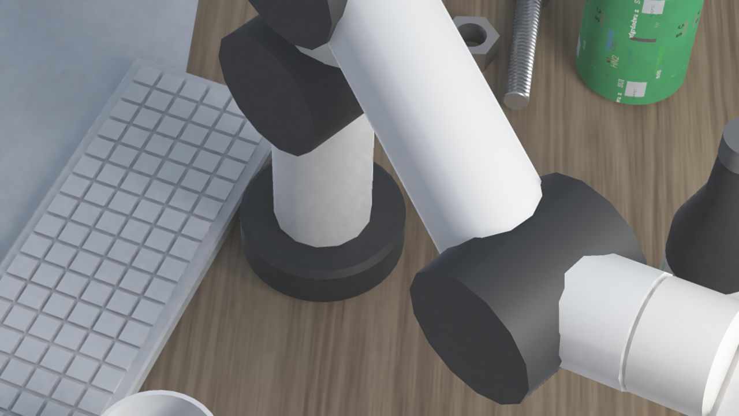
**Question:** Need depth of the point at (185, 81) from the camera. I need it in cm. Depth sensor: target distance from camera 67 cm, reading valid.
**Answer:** 67

